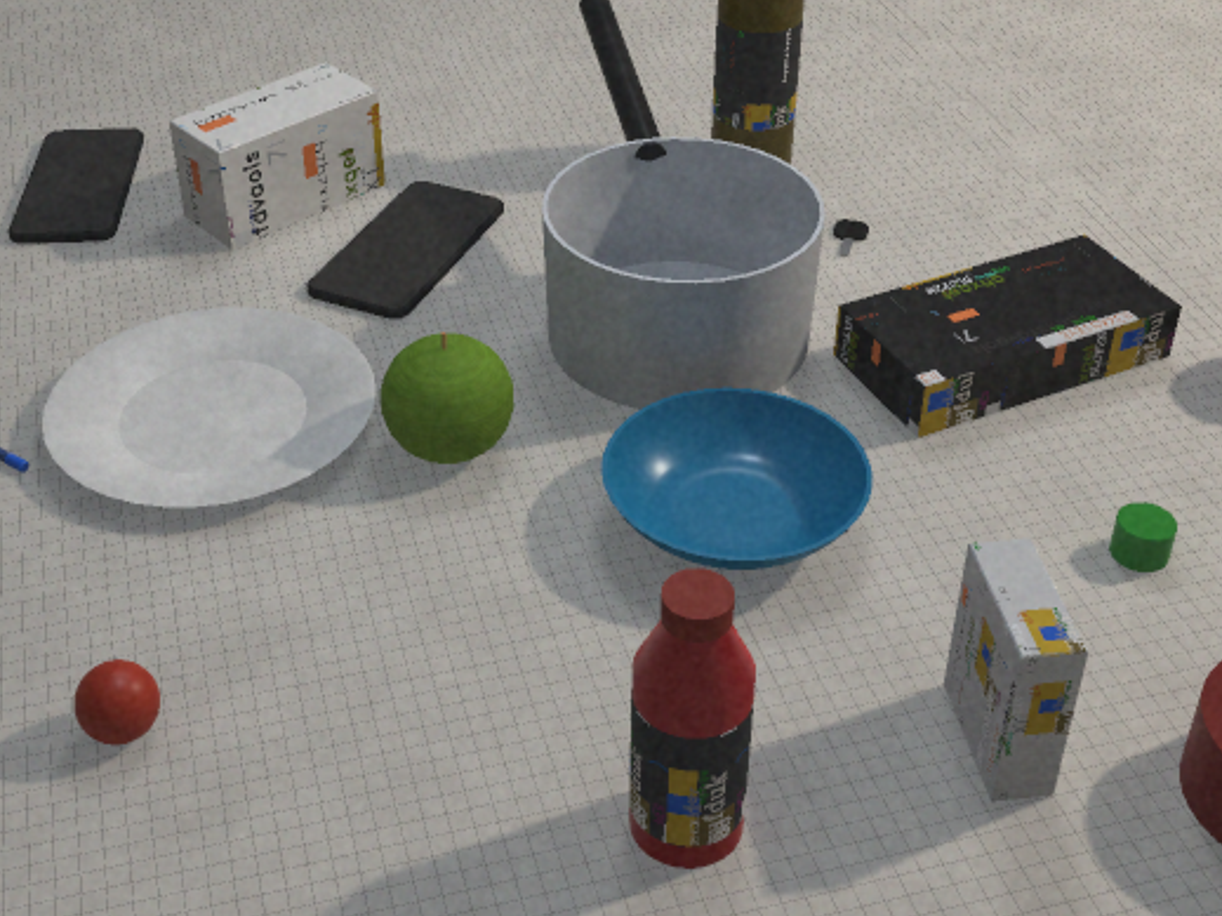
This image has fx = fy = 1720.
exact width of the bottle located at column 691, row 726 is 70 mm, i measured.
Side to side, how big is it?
70 mm
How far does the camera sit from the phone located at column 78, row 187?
around 1711 mm
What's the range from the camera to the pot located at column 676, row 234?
around 1592 mm
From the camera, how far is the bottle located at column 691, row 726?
around 988 mm
